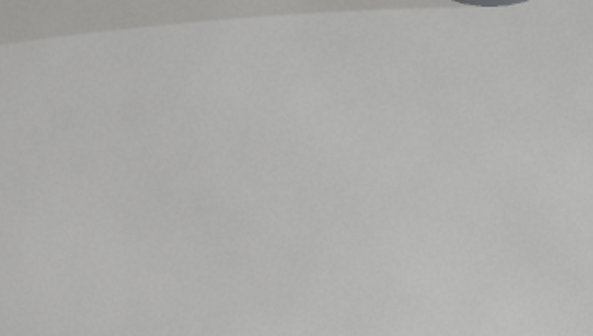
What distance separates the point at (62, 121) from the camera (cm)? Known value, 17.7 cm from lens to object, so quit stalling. 17.7 cm.
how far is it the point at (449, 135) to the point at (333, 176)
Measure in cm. About 3.3 cm.
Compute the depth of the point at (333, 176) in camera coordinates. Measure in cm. About 17.3 cm.
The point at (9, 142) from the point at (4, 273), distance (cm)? About 3.8 cm.
